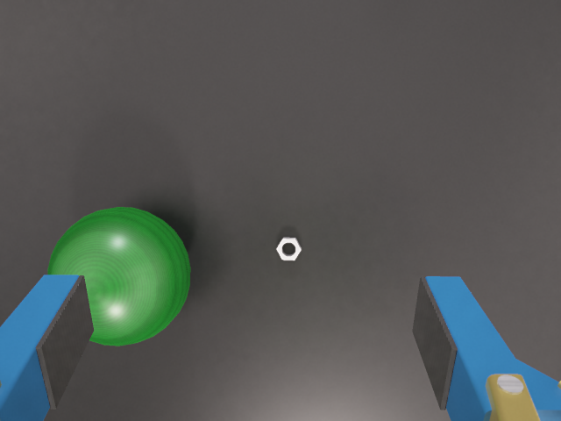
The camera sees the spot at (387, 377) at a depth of 0.25 meters.
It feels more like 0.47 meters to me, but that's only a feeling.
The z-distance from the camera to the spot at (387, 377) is 0.25 meters.
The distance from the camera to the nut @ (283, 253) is 0.24 meters.
